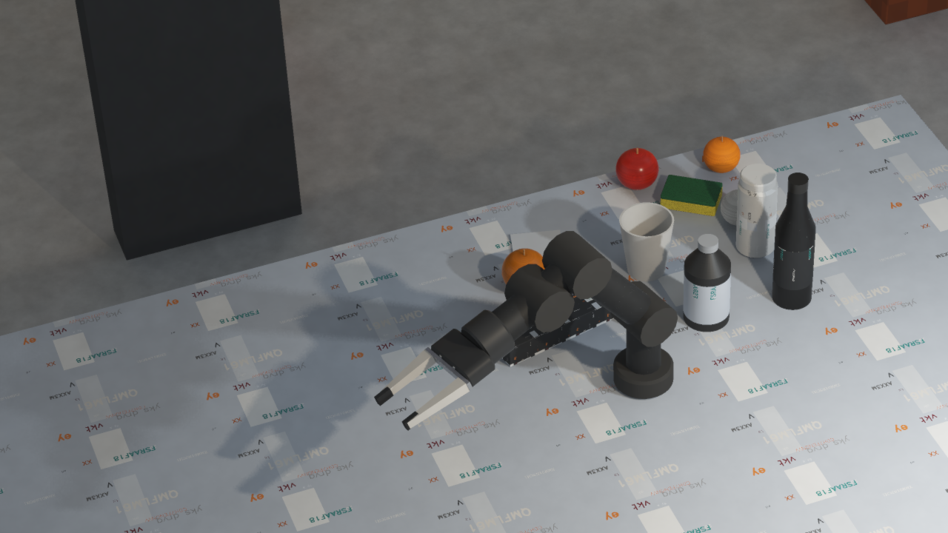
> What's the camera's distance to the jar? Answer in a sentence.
The camera sees the jar at a depth of 3.96 m.
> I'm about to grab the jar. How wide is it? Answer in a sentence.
The width of the jar is 0.06 m.
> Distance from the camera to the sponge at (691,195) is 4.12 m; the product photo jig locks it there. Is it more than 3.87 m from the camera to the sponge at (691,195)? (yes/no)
Yes
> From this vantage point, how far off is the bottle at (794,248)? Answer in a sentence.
The bottle at (794,248) has a depth from the camera of 3.87 m.
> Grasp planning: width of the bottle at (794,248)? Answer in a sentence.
The physical width of the bottle at (794,248) comes out to 0.06 m.
